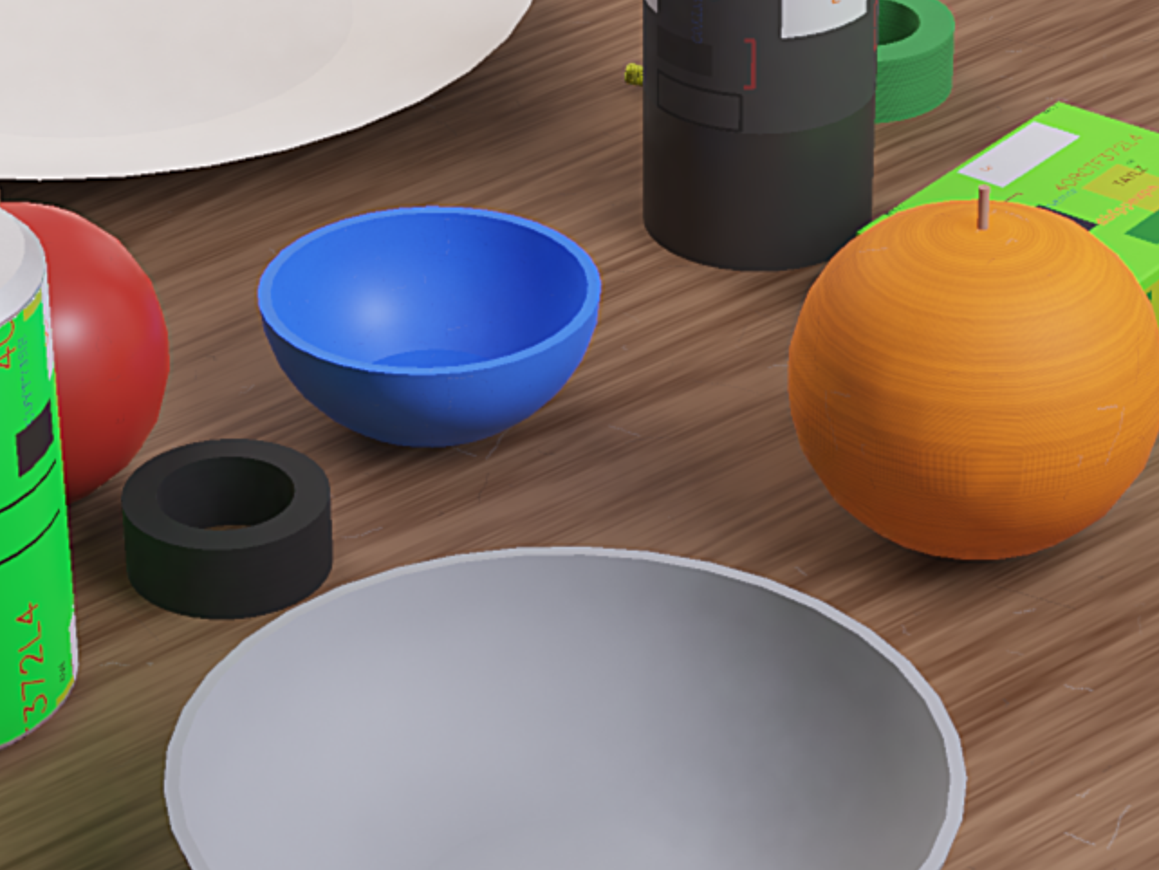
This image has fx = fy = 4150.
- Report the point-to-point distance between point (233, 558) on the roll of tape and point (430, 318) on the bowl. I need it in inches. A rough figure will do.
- around 5 inches
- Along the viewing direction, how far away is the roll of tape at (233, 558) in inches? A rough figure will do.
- around 37 inches
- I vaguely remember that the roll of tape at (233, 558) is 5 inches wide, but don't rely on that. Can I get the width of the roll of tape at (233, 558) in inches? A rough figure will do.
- around 2 inches
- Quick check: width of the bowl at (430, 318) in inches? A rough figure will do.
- around 3 inches
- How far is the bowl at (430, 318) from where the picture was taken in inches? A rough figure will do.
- around 41 inches
